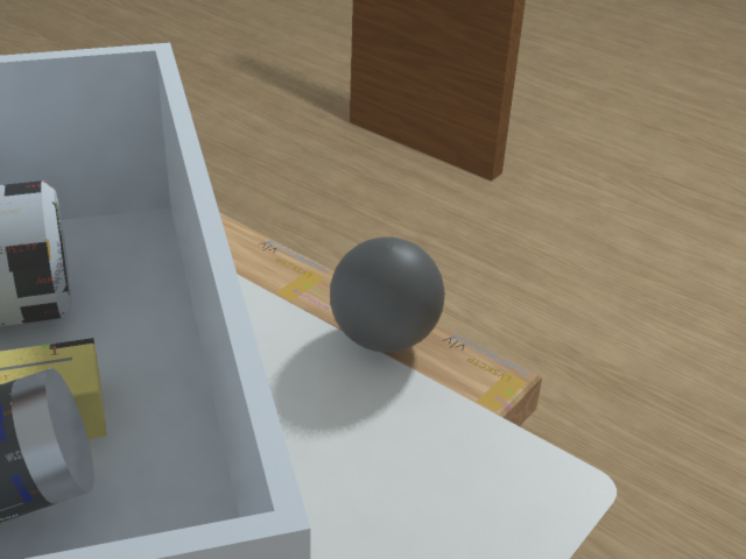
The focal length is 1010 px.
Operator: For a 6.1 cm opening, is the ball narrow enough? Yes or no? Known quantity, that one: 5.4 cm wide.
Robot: Yes
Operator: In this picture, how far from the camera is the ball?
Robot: 46.2 cm
